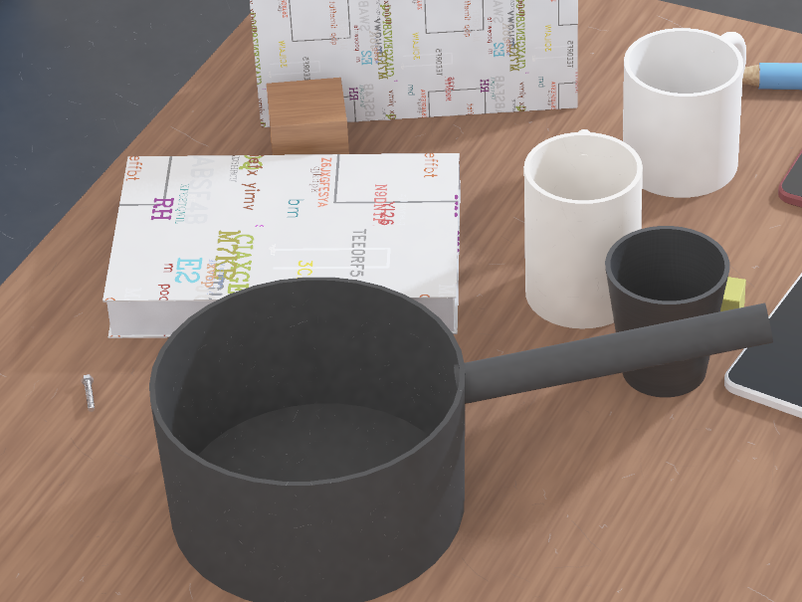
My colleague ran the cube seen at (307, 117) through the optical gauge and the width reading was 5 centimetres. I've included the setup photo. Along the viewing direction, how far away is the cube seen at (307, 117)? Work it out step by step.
Physical span = 5.0 cm (your figure)
Endpoints: (270, 121), (345, 115)
Apparent span = √((345 - 270)² + (121 - 115)²) = 75 px
Focal length ≈ 2680 px
Depth = focal length × physical span / apparent span = 2680 × 5.0 / 75 = 178.7 cm
